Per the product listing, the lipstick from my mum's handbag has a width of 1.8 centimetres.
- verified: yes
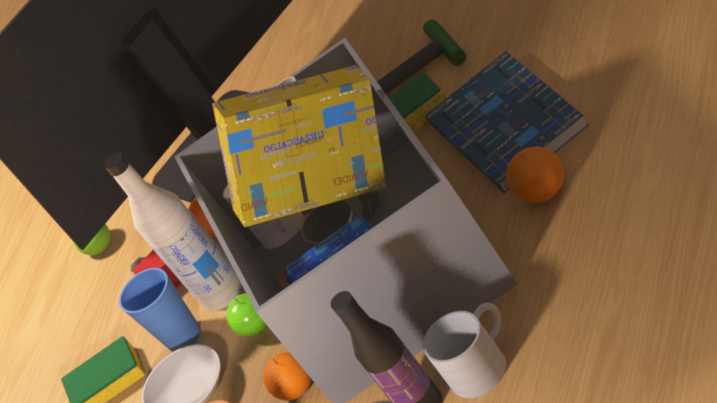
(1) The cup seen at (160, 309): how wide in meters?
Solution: The width across the cup seen at (160, 309) works out to 0.07 m.
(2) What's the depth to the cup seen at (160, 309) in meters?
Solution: The depth of the cup seen at (160, 309) is 2.9 m.
